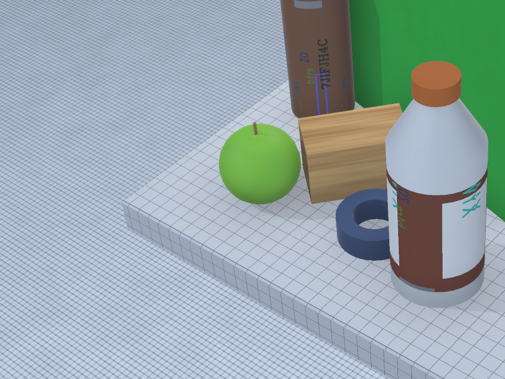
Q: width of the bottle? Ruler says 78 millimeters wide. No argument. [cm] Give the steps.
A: Physical size ≈ 7.8 cm (your figure)
There's nothing to calculate: the width is 7.8 cm.
